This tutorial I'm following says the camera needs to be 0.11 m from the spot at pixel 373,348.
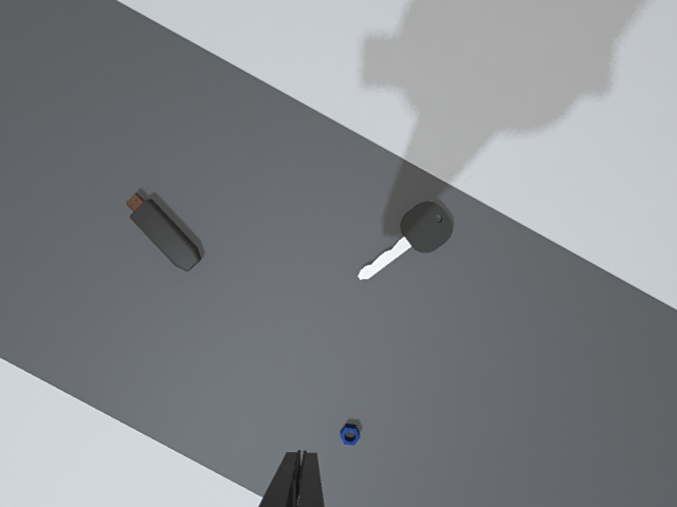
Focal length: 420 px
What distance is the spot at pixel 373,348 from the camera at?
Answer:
about 0.23 m
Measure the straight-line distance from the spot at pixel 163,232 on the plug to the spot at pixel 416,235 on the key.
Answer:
about 0.13 m
